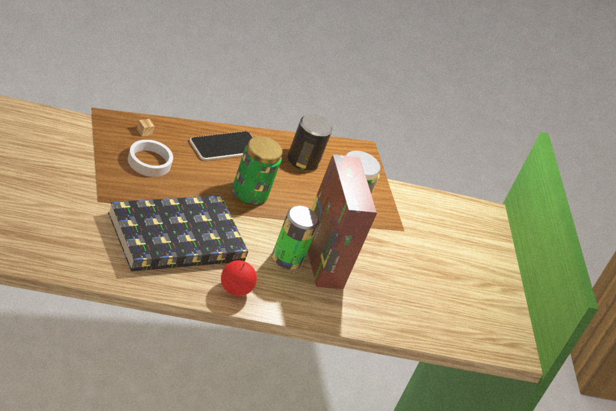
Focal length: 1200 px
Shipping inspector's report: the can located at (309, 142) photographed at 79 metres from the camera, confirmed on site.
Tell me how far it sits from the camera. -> About 2.63 metres, going by the photo. Is 79 metres a typo?
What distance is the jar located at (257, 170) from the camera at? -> About 2.48 metres.
